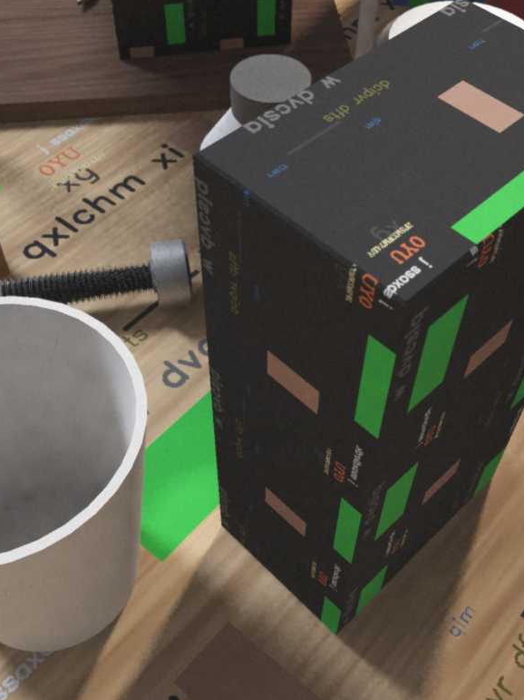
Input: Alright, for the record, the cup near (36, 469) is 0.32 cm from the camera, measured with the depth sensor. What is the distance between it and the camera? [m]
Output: Roughly 0.321 m. The 0.32 cm figure must have the wrong number or unit.
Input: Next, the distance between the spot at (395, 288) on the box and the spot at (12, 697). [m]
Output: 0.214 m.
